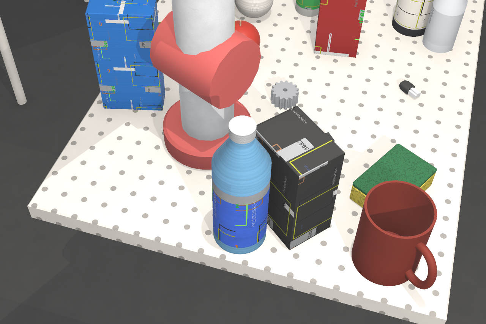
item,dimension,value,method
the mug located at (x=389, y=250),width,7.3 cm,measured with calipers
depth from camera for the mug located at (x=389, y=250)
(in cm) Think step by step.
True span ≈ 7.3 cm (as stated)
Edges: (357, 230), (429, 236)
Apparent span = √((429 − 357)² + (236 − 230)²) = 72 px
Focal length ≈ 680 px
Depth = focal length × true span / apparent span = 680 × 7.3 / 72 = 68.9 cm
